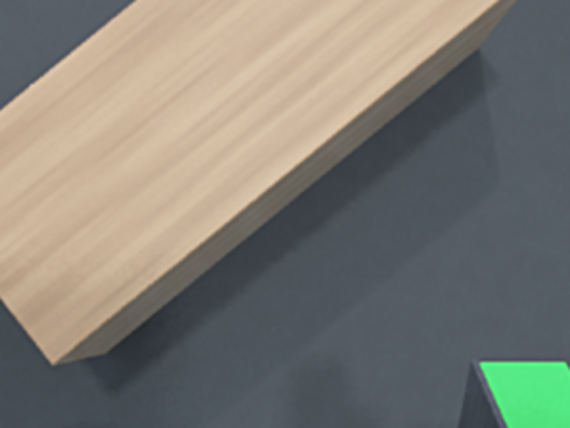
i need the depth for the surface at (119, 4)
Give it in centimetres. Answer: 26.9
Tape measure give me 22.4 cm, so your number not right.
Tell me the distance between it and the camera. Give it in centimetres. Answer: 22.4
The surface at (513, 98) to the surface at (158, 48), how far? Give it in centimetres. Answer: 9.9
